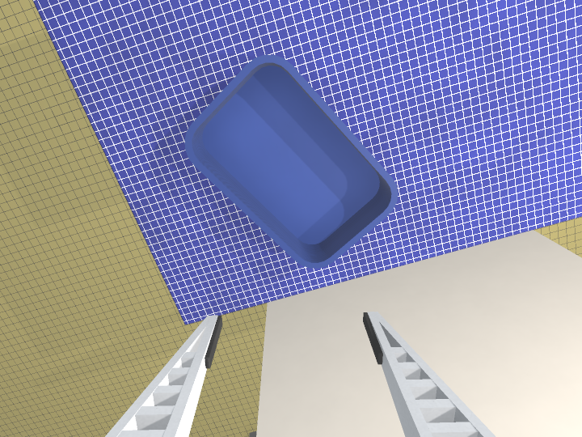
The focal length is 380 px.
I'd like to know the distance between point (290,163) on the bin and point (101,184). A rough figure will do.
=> 111 cm.
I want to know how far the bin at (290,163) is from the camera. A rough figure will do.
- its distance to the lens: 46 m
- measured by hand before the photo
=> That 46 m doesn't fit this picture. I'd estimate 46 cm.
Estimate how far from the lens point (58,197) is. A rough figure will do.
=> 135 cm.
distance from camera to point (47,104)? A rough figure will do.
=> 124 cm.
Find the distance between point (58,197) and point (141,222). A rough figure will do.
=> 108 cm.
